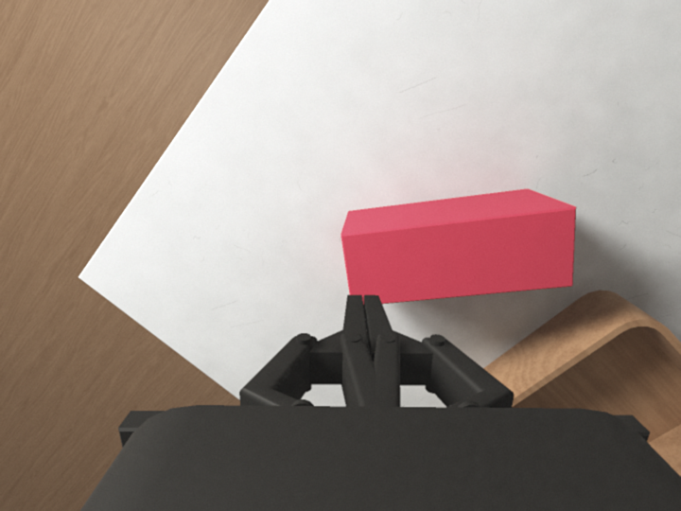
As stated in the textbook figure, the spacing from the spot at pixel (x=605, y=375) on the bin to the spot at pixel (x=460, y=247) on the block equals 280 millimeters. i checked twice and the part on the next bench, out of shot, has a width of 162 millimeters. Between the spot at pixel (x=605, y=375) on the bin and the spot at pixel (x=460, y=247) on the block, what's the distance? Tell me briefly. Straight line: 280 millimeters.
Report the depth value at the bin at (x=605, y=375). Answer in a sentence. It's 430 millimeters away.
